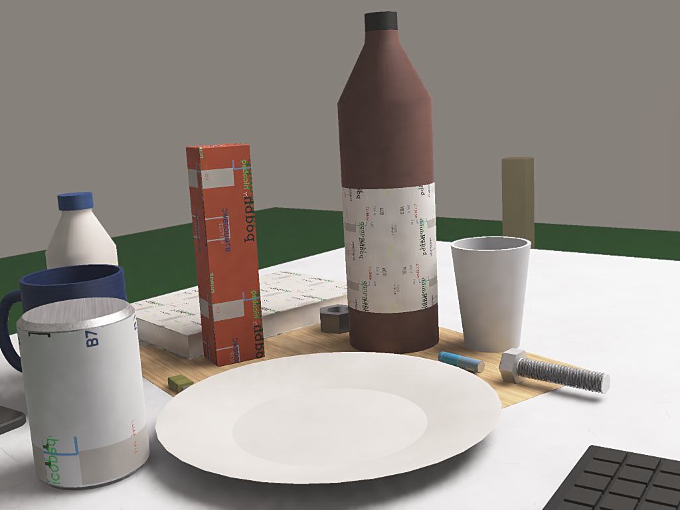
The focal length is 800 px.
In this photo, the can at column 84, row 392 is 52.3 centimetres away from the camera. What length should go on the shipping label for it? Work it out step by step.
Distance from the camera ≈ 52.3 cm (your figure)
Endpoints: (73, 300), (98, 487)
Size in the image = √((98 − 73)² + (487 − 300)²) = 189 px
Physical size = distance from the camera × size in the image ÷ focal length = 52.3 × 189 ÷ 800 = 12.4 cm
